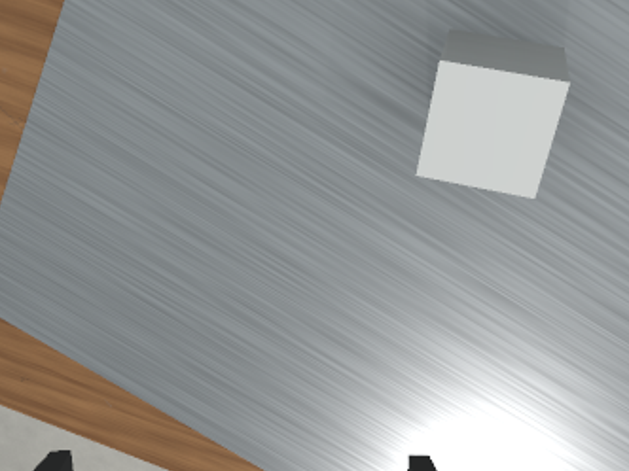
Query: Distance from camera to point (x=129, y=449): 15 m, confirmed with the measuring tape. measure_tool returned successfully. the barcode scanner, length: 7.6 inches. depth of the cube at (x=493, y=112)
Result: About 8.4 inches.
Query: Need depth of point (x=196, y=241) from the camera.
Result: About 11.9 inches.
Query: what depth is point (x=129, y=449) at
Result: I think there's been a mix-up: it looks like 14.7 inches, not 15 m.
